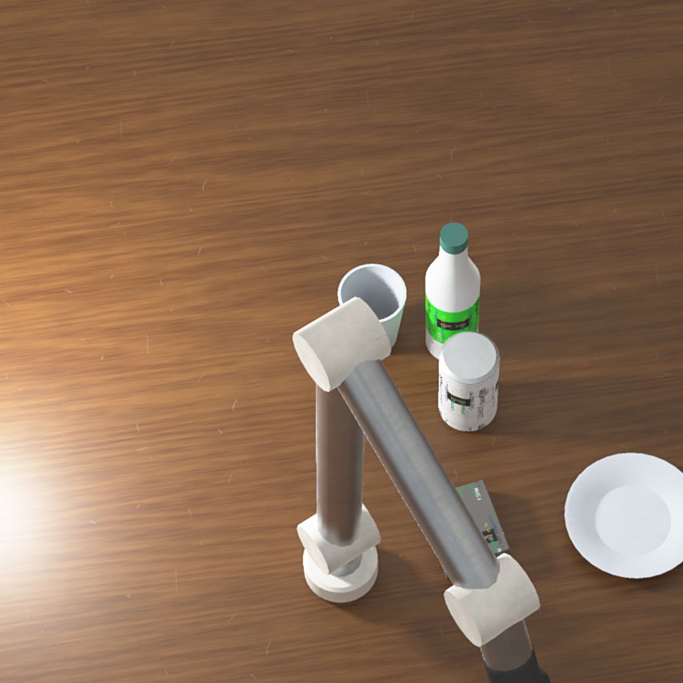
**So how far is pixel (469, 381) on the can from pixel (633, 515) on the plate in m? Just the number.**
0.24

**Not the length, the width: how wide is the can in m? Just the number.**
0.06

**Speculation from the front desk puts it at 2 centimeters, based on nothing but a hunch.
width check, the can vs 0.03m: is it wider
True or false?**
true

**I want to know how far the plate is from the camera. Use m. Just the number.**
2.87

